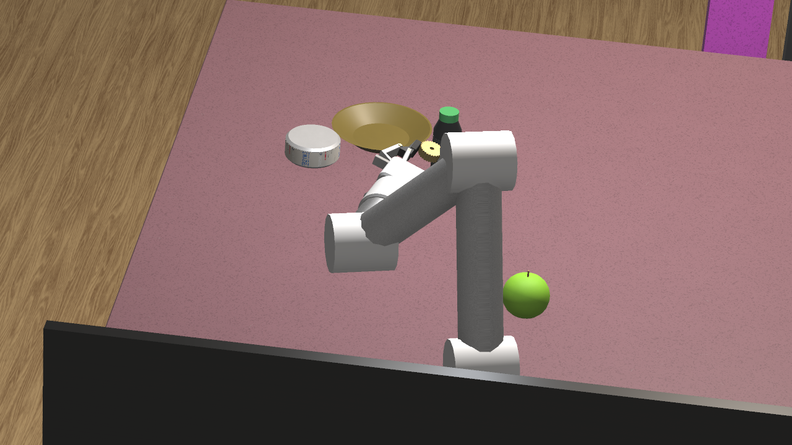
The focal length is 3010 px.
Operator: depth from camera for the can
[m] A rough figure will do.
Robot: 4.6
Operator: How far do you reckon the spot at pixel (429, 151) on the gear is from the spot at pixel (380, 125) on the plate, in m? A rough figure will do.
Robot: 0.5
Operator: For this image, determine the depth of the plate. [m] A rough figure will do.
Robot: 4.8
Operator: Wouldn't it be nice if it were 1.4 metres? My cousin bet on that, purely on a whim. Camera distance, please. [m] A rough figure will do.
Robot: 4.8
